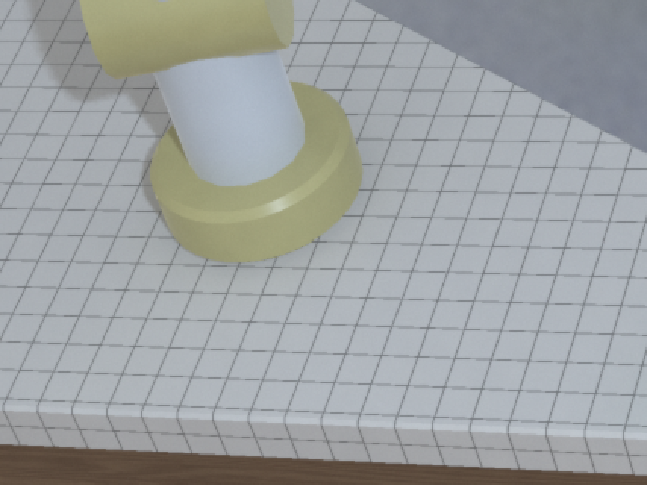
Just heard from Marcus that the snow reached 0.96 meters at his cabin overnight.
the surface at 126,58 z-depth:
1.39 meters
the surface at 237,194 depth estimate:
1.45 meters
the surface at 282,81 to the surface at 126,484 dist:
0.88 meters
